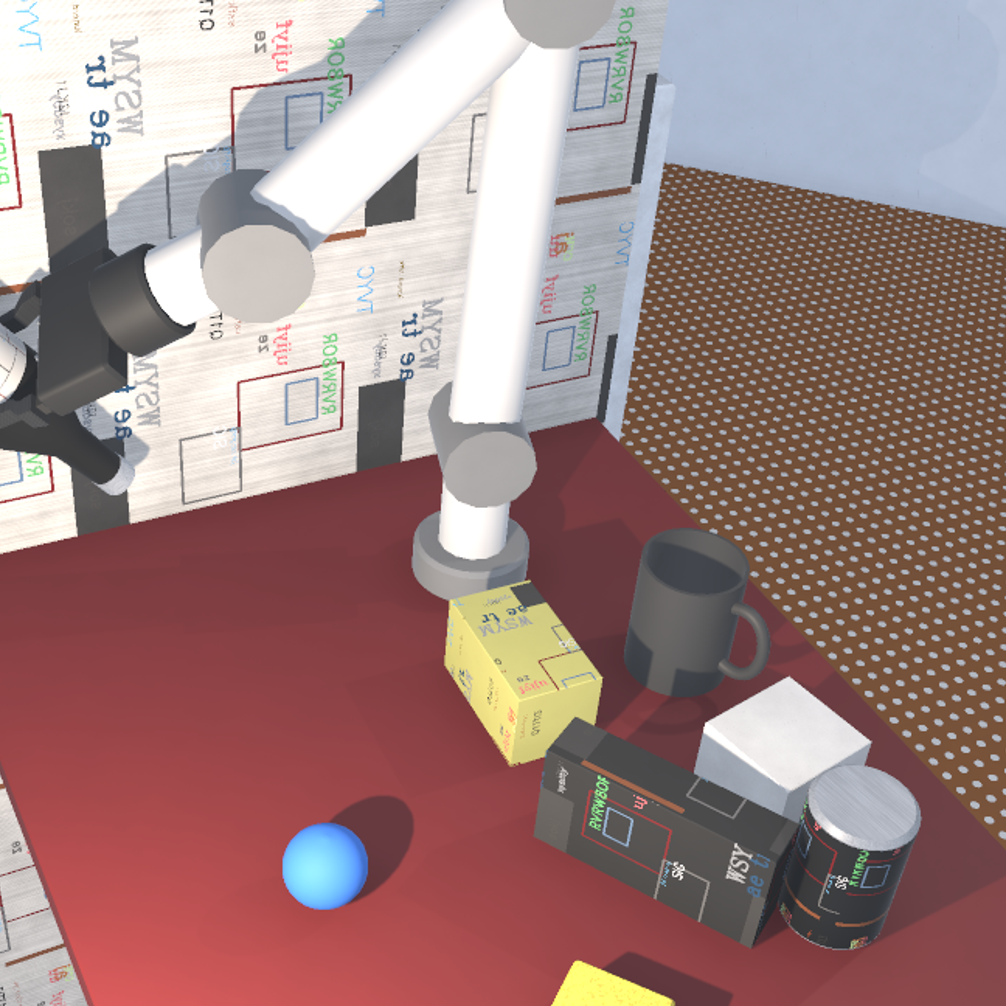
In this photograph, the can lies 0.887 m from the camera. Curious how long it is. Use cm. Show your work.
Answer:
Distance ≈ 88.7 cm (from the question)
Endpoints: (818, 945), (876, 771)
Apparent size = √((876 - 818)² + (945 - 771)²) = 183 px
Focal length ≈ 1590 px
Real size = distance × apparent size / focal length = 88.7 × 183 / 1590 = 10.2 cm
